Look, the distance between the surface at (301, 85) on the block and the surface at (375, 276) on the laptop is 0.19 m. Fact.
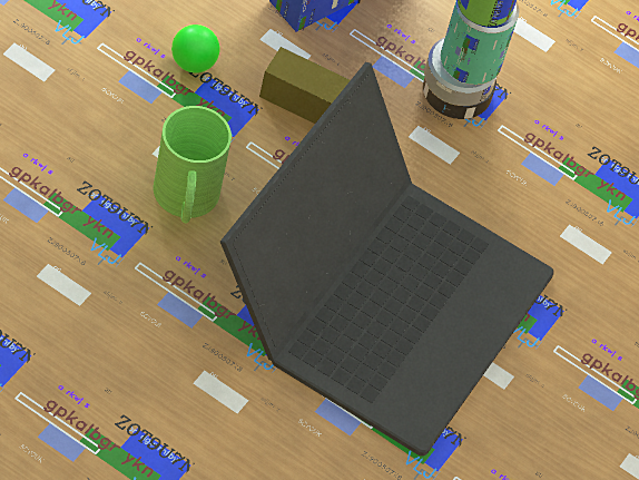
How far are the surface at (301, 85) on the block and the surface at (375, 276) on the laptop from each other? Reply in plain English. It's 0.19 m, as stated.
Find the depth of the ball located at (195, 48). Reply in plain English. The camera is 2.47 m from the ball located at (195, 48).
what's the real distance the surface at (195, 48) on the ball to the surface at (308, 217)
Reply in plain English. 0.22 m
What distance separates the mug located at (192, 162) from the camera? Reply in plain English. The camera is 2.35 m from the mug located at (192, 162).
